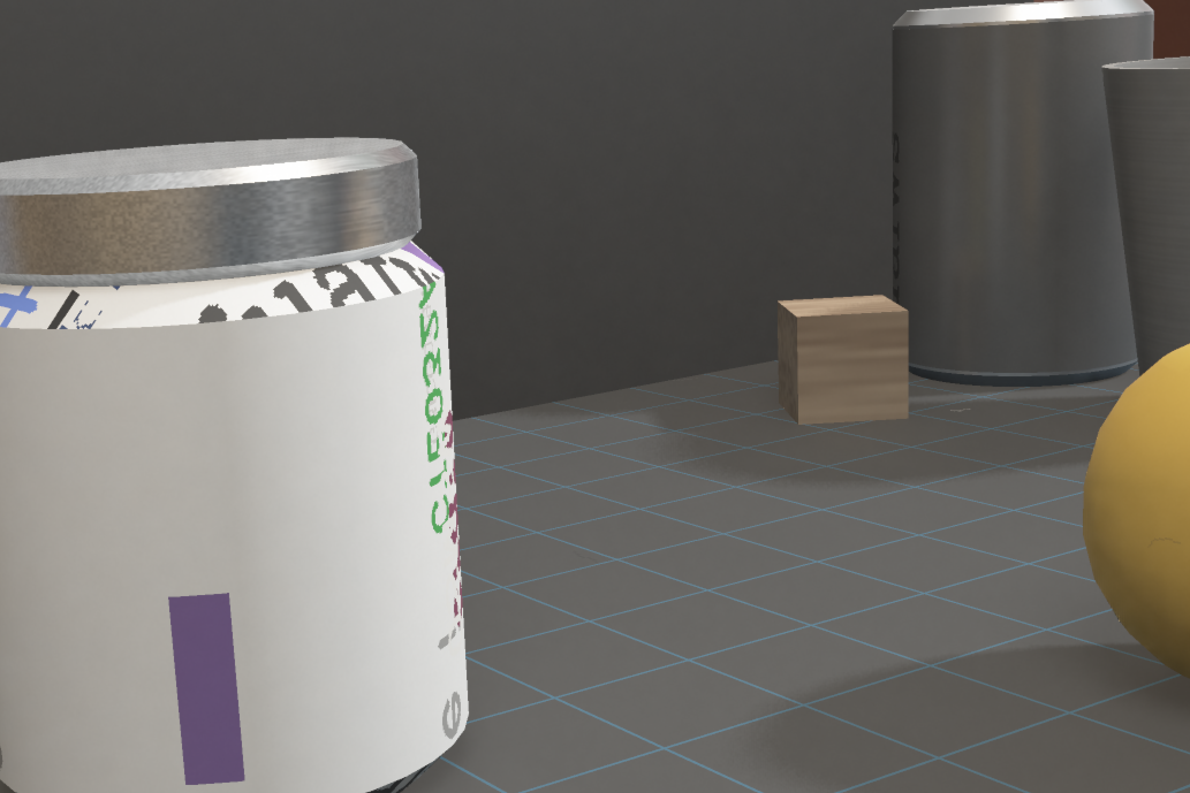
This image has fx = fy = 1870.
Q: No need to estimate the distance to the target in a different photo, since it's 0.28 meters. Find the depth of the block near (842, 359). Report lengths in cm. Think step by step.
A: Real size ≈ 3.5 cm
Edge pixels: (779, 361), (907, 358)
Size in pixels = sqrt((907 - 779)^2 + (361 - 358)^2) = 128 px
Depth = focal length * real size / size in pixels = 1870 * 3.5 / 128 = 51.1 cm
